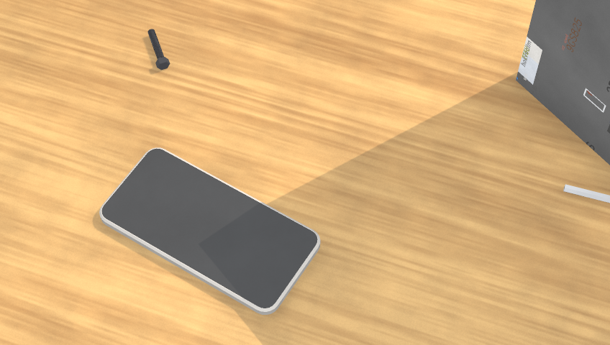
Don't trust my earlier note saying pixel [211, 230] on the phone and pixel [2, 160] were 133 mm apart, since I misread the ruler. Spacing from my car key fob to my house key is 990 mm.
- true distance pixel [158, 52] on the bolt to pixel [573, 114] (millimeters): 327
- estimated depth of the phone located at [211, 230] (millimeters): 785
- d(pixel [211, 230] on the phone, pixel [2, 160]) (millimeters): 175
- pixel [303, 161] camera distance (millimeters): 825
